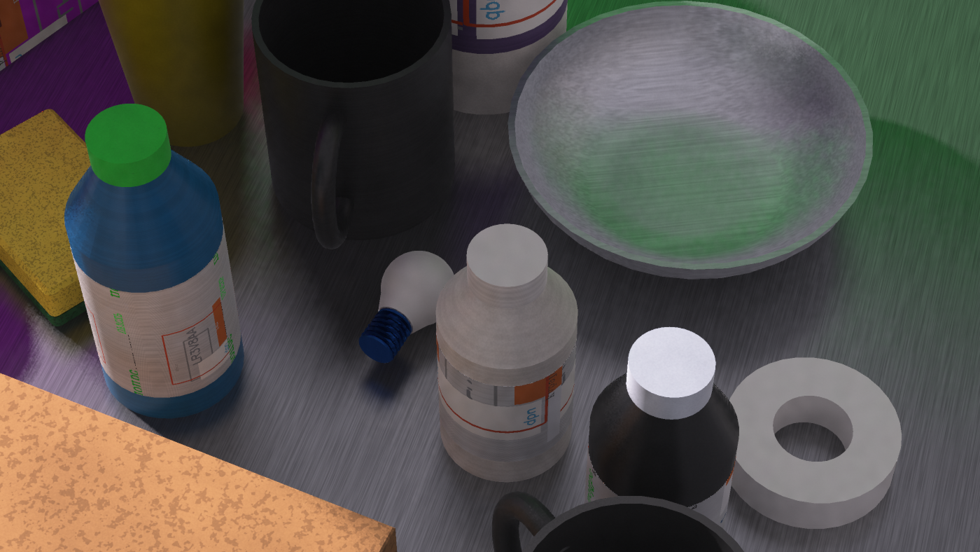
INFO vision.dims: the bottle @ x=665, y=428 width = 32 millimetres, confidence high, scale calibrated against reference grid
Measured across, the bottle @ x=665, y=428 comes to 32 millimetres.
